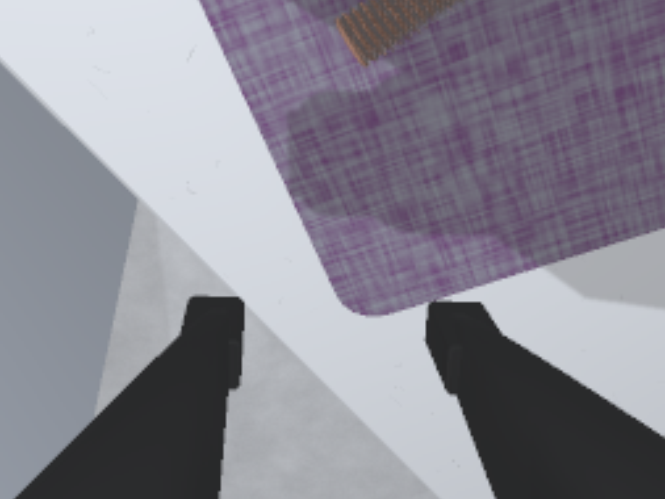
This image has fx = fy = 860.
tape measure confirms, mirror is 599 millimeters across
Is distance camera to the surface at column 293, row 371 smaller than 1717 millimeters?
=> yep
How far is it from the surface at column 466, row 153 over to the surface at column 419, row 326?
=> around 68 millimeters
